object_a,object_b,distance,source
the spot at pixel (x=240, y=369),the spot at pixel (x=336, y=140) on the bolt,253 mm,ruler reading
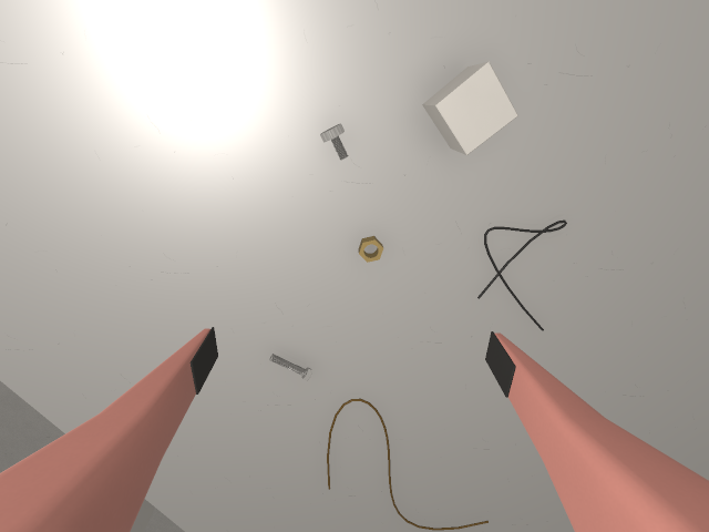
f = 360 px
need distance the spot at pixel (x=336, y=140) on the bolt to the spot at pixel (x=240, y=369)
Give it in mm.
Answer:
253 mm.
